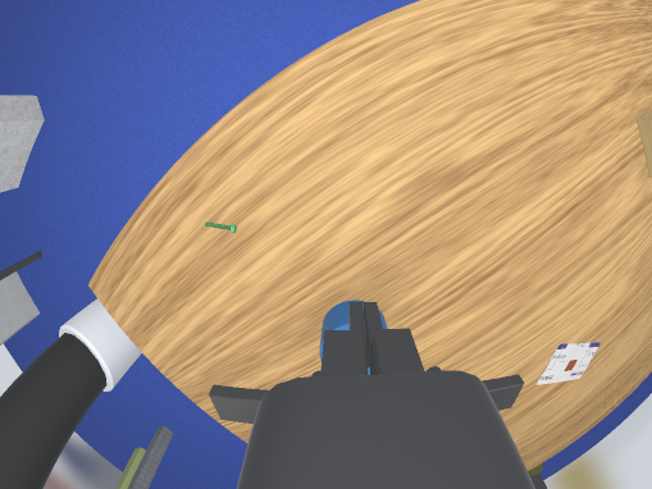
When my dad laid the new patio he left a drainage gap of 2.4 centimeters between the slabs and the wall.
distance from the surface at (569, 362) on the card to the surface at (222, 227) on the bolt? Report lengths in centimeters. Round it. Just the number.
35
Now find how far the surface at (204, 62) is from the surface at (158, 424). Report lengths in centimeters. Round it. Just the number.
233
